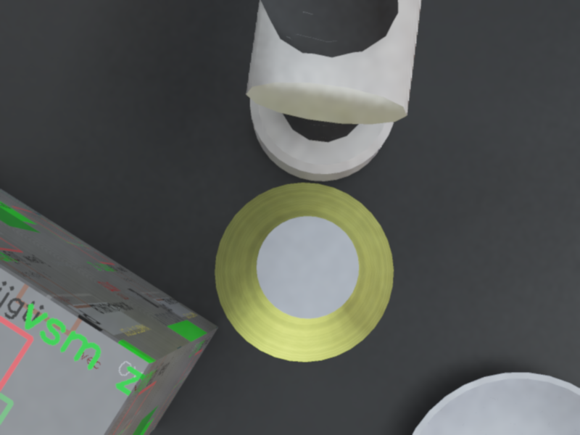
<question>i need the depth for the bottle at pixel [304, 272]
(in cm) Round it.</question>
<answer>roughly 24cm</answer>
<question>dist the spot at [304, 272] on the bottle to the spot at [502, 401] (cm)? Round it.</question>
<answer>roughly 22cm</answer>
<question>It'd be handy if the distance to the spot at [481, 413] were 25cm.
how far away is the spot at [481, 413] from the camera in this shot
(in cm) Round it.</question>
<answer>roughly 42cm</answer>
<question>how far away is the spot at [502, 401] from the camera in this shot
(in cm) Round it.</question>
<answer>roughly 42cm</answer>
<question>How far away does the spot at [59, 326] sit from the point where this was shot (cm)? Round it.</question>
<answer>roughly 23cm</answer>
